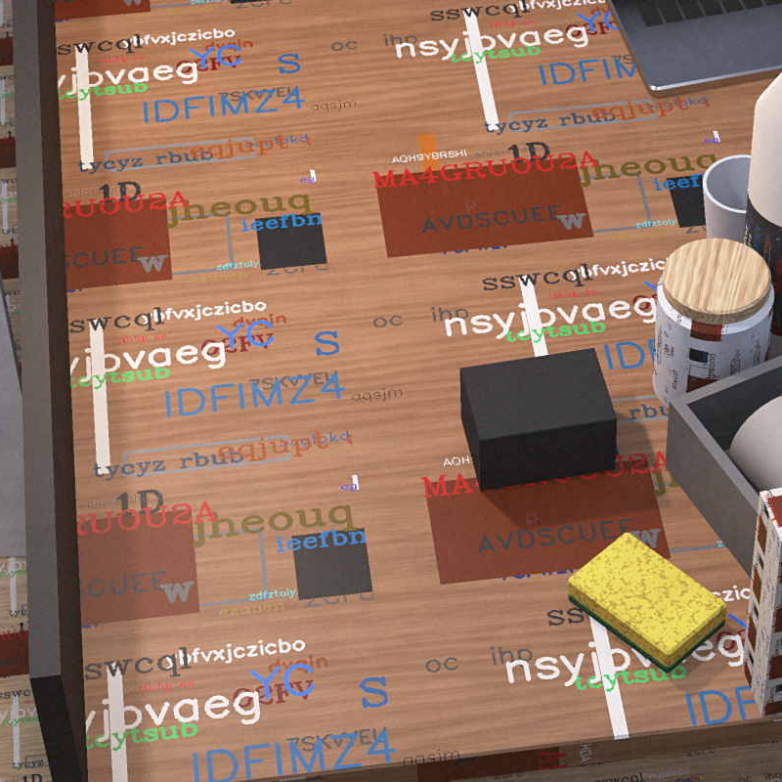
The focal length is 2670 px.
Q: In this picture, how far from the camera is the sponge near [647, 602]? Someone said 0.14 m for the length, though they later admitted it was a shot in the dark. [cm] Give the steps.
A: Actual size ≈ 10.3 cm
Edges: (592, 560), (702, 642)
Size in the image = √((702 - 592)² + (642 - 560)²) = 137 px
Distance = focal length × actual size / size in the image = 2670 × 10.3 / 137 = 200.7 cm
